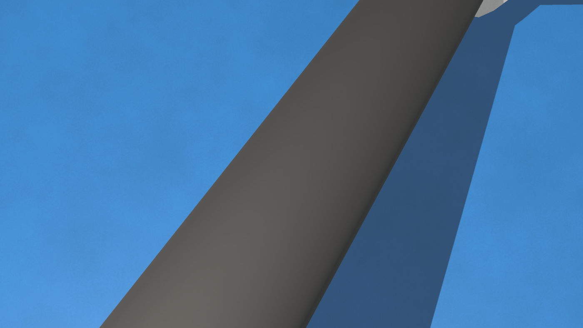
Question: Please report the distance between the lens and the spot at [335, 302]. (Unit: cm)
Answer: about 59.4 cm

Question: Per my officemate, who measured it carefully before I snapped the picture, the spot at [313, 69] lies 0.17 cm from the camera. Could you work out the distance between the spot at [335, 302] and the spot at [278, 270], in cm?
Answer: about 31.2 cm

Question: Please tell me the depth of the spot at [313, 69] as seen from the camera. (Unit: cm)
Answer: I think there's been a mix-up: it looks like 38 cm, not 0.17 cm.

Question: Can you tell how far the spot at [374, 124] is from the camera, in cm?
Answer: about 35.6 cm

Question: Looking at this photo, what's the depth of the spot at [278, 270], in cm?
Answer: about 28.6 cm

